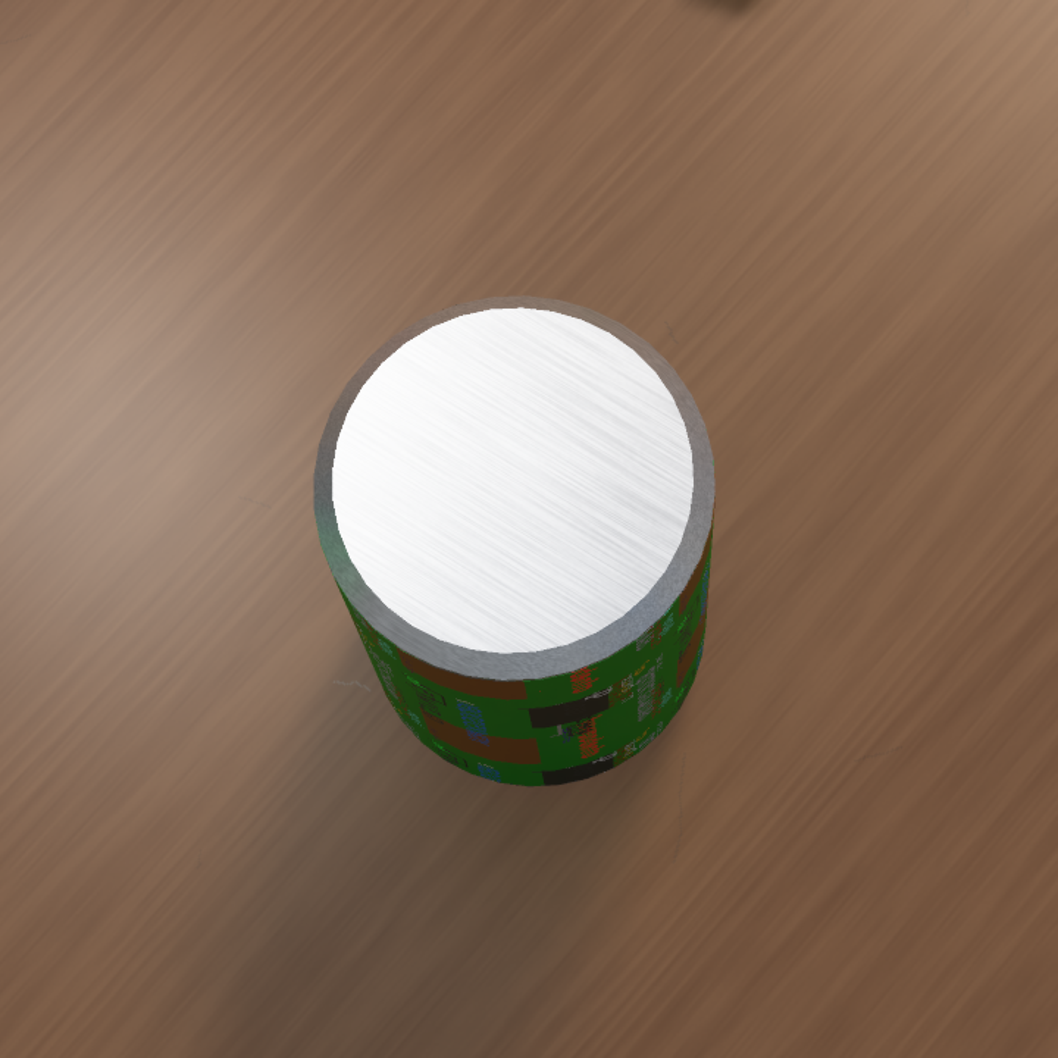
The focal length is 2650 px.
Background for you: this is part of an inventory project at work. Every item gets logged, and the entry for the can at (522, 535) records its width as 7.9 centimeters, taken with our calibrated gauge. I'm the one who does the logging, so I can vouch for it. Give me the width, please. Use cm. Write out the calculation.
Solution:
Physical span ≈ 7.9 cm, as given
Answer: 7.9 cm
